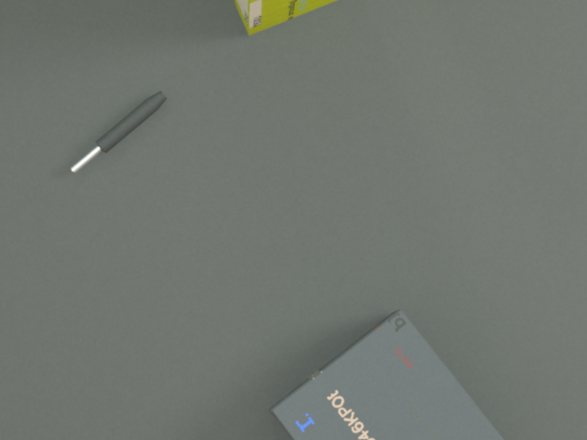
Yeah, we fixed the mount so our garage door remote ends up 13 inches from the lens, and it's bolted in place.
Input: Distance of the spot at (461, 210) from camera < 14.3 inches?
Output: no
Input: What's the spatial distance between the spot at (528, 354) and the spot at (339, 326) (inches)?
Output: about 3.5 inches
